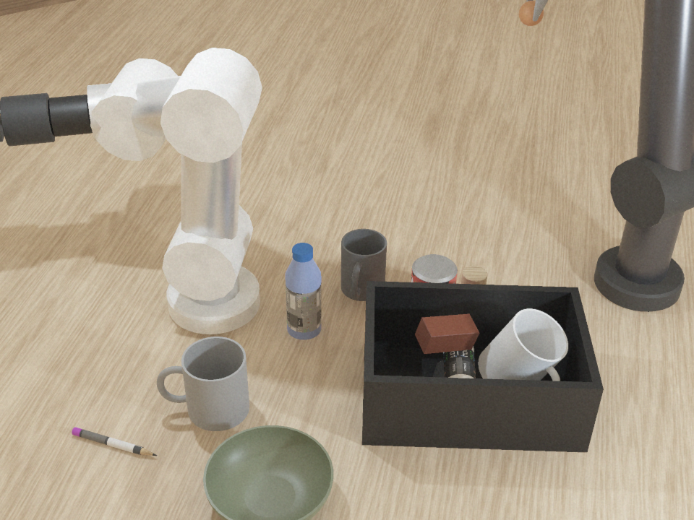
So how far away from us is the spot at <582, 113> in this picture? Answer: About 1.98 metres
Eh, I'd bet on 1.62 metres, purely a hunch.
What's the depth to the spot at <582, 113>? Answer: About 1.98 metres
